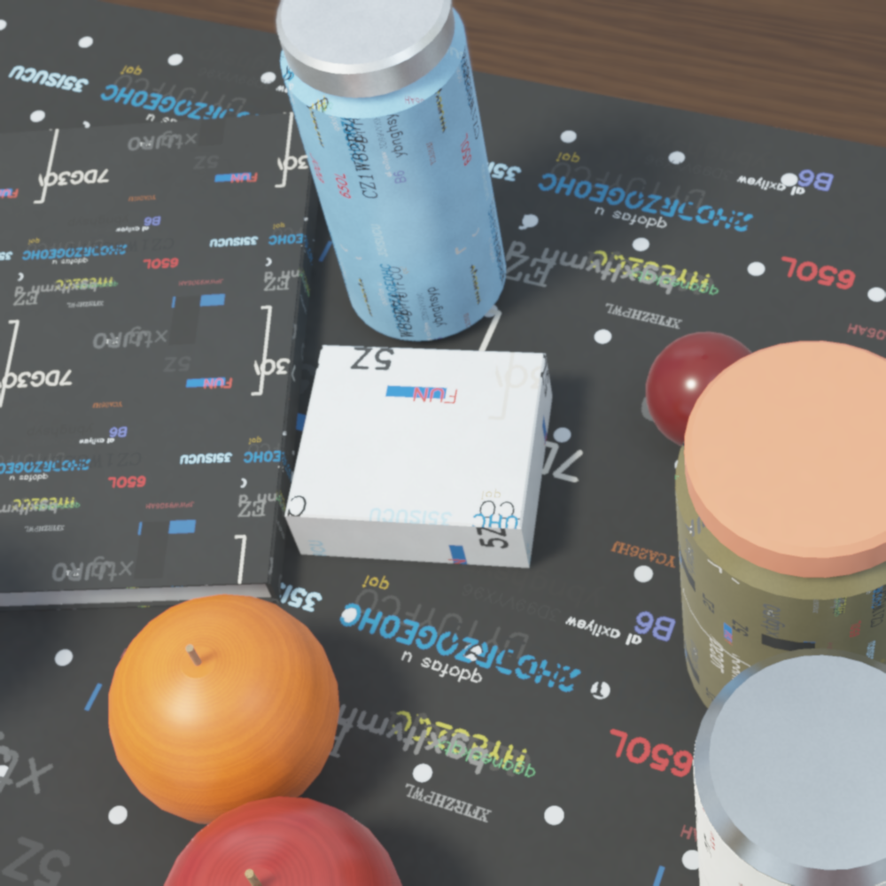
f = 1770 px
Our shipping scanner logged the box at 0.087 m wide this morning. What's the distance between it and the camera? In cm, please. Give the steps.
Physical size = 8.7 cm (given)
Edges: (300, 446), (542, 461)
Apparent size = √((542 − 300)² + (461 − 446)²) = 242 px
Depth = focal length × physical size ÷ apparent size = 1770 × 8.7 ÷ 242 = 63.6 cm
